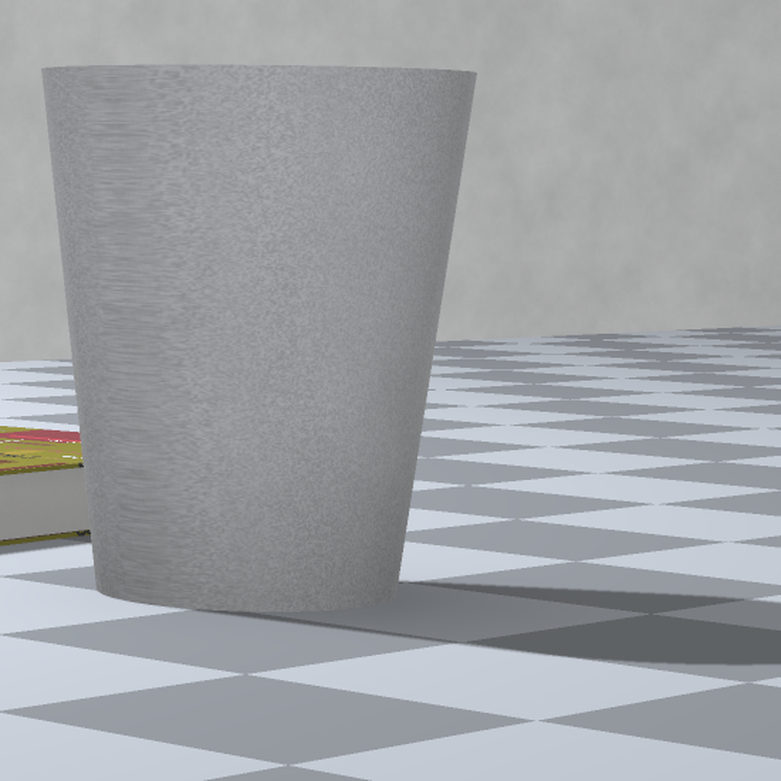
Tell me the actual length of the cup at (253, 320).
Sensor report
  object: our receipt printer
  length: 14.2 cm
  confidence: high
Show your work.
Distance from the camera ≈ 60.1 cm
Edge pixels: (259, 66), (259, 611)
Span in pixels = 611 - 66 = 545 px
Focal length ≈ 3320 px
Real span = distance from the camera · span in pixels / focal length = 60.1 · 545 / 3320 = 9.9 cm
